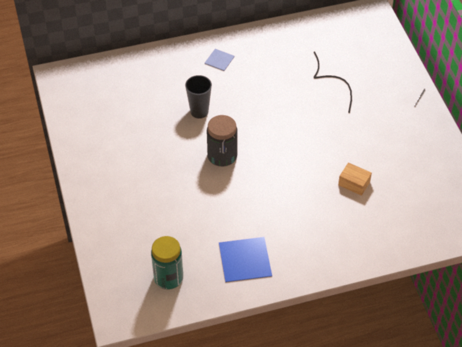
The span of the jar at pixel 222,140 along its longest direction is 0.4 feet.
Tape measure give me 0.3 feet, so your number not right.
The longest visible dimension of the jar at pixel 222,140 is 0.3 feet.
